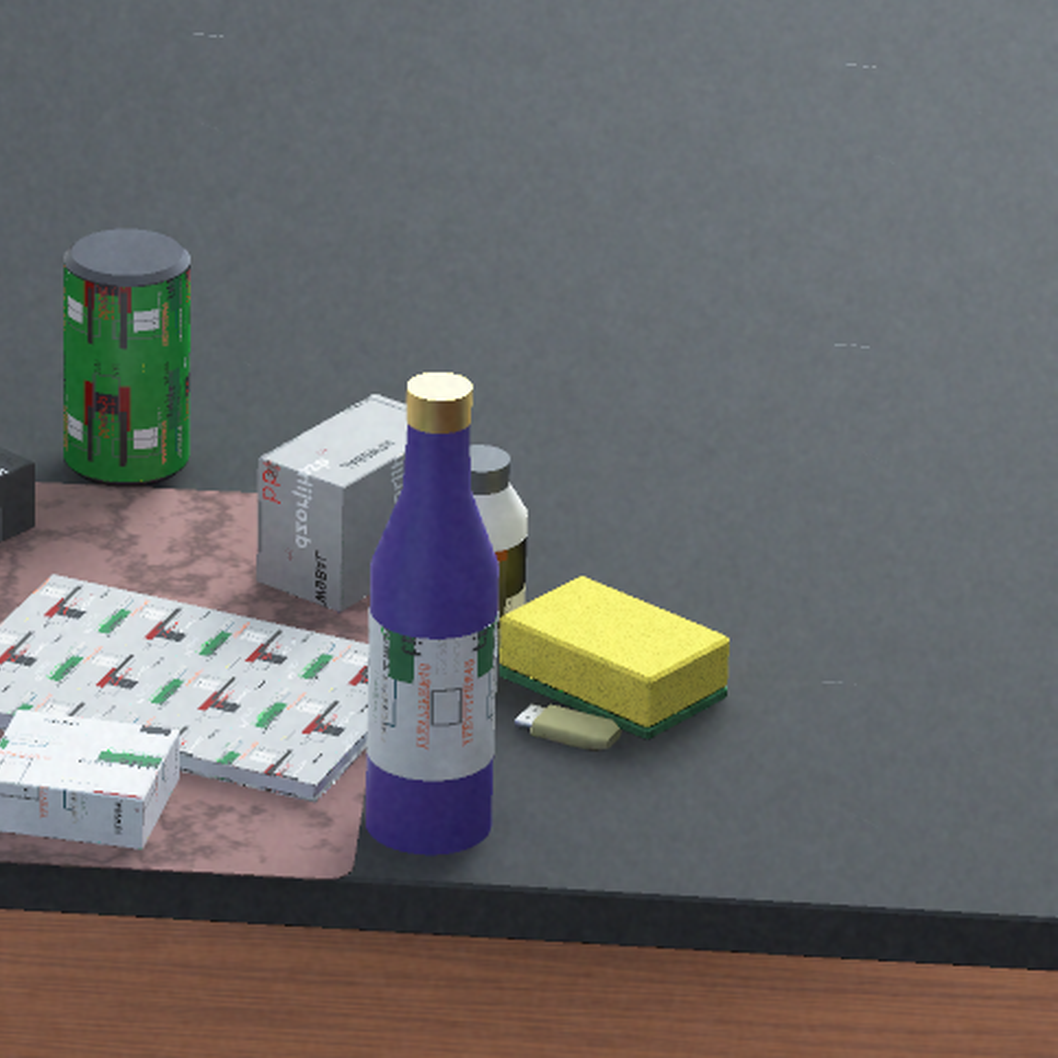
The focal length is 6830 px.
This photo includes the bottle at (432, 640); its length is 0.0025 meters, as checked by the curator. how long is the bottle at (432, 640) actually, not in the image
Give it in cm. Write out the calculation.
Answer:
0.0025 meters can't be right, so I'll go by the picture.
Distance from the camera ≈ 318.7 cm
Edge pixels: (427, 853), (440, 374)
Apparent size = √((440 - 427)² + (853 - 374)²) = 479 px
Real size = distance from the camera × apparent size / focal length = 318.7 × 479 / 6830 = 22.4 cm
